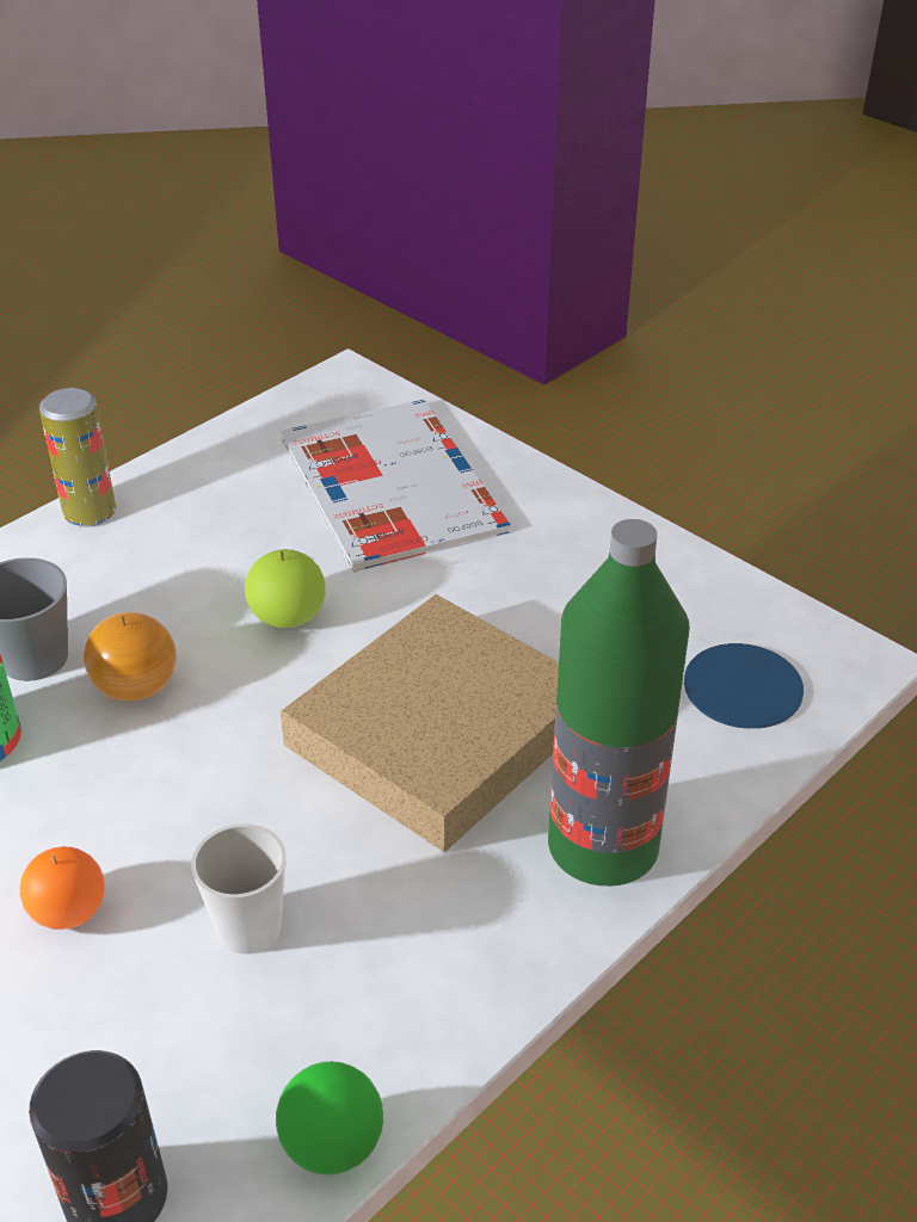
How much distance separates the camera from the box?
~1214mm

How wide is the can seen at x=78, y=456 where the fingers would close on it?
~52mm

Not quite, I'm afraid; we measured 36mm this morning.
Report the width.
36mm

